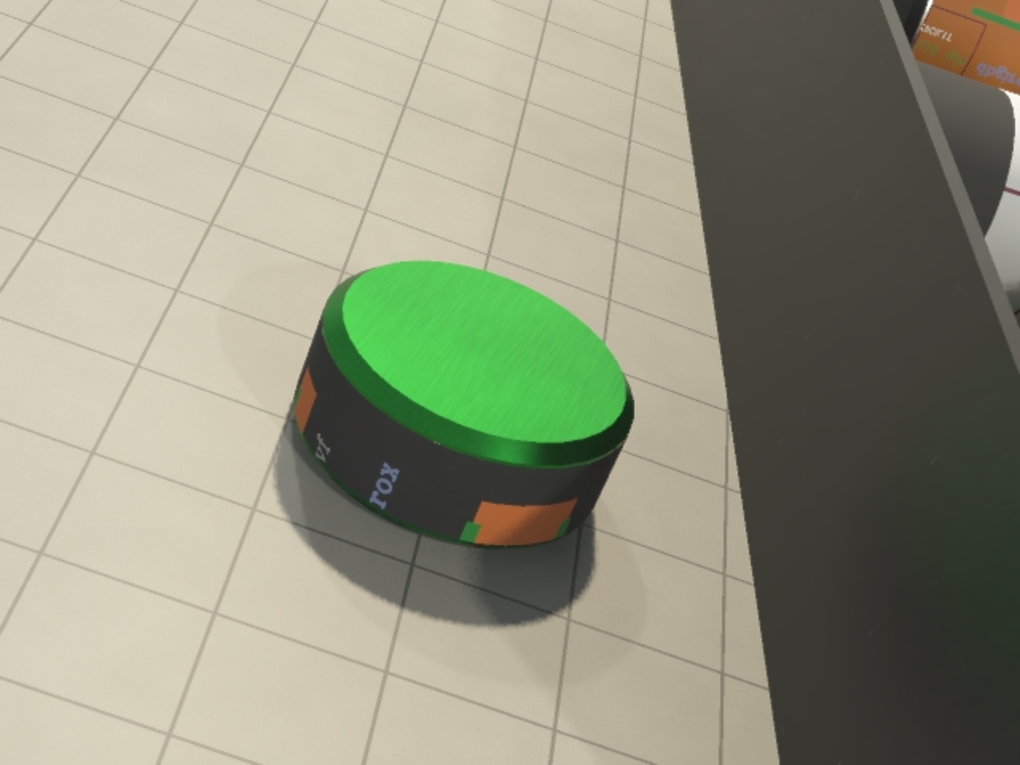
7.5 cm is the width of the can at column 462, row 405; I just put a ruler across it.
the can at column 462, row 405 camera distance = 43.9 cm.
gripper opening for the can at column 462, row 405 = 7.5 cm.
